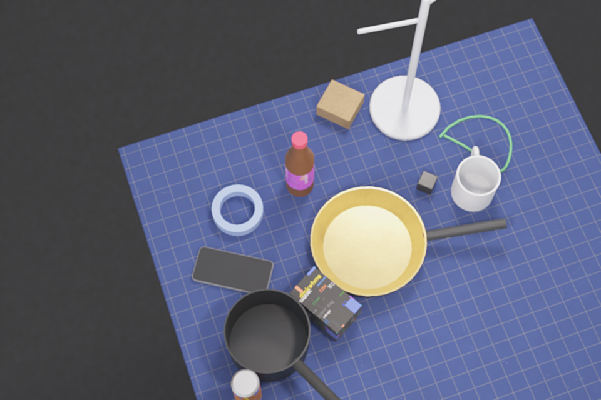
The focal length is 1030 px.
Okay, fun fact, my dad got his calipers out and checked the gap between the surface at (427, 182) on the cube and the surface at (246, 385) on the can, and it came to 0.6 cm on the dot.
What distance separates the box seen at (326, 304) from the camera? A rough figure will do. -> 2.1 m.
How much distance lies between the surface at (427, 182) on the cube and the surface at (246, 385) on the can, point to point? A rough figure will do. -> I think there's been a mix-up: it looks like 0.6 m, not 0.6 cm.
